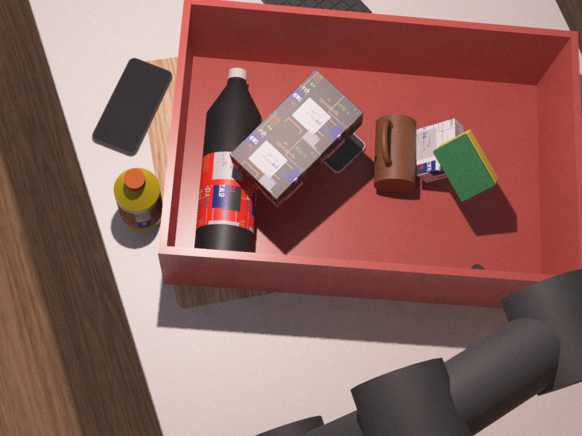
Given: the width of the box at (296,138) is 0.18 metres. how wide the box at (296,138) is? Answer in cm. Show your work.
Real size ≈ 18.0 cm (given)
There's nothing to calculate: the width is 18.0 cm.
